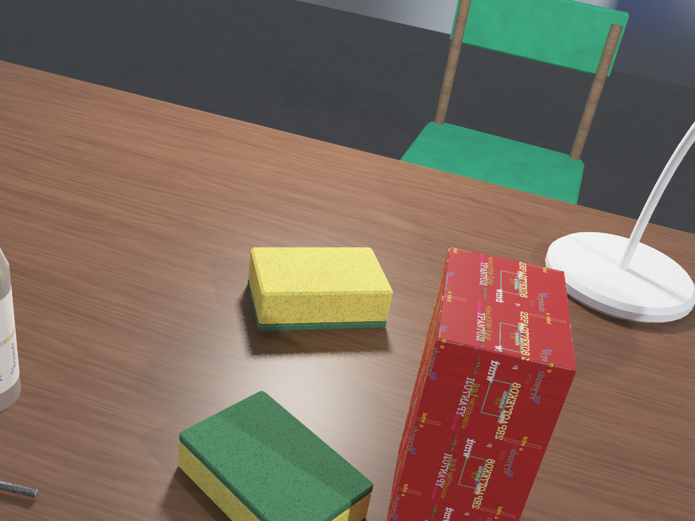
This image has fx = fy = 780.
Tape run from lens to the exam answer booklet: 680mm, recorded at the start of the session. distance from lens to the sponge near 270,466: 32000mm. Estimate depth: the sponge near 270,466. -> 32000mm can't be right. It looks like about 474mm.
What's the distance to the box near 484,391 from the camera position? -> 390mm
